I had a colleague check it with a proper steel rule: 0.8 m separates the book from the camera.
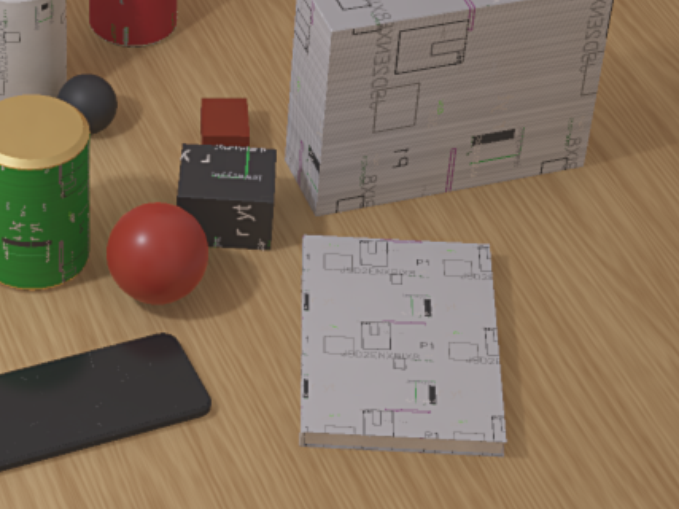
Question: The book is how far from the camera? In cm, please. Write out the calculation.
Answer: Distance from the camera ≈ 80.0 cm (from the question)
So the depth is 80.0 cm.
